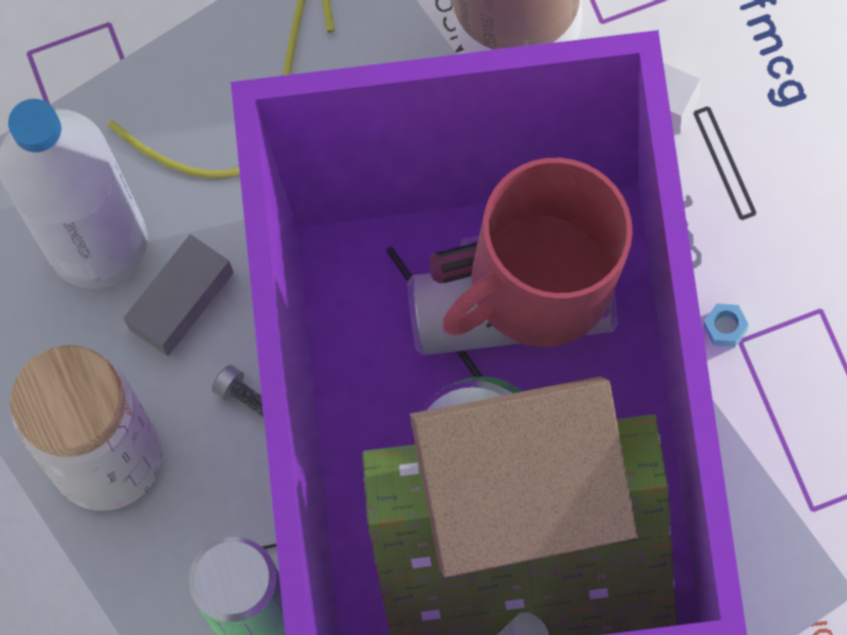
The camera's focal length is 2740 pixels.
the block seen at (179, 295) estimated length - 8cm
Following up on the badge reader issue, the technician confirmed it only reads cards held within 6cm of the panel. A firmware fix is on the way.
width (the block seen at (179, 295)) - 4cm
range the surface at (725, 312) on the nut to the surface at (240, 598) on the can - 39cm
